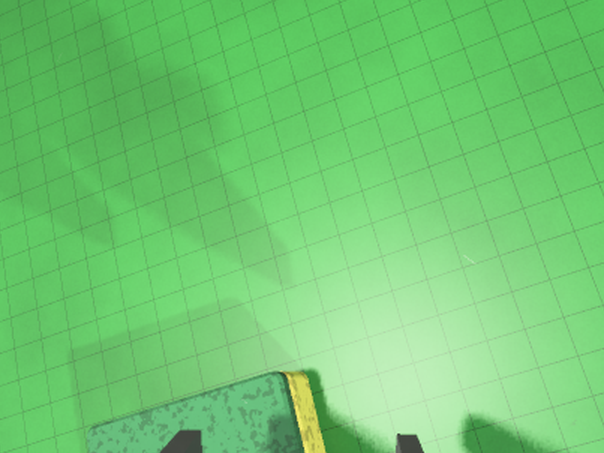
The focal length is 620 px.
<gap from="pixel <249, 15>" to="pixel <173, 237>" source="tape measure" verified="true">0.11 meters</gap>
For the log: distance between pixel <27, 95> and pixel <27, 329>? 0.119 meters.
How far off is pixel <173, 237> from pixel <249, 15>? 0.11 meters.
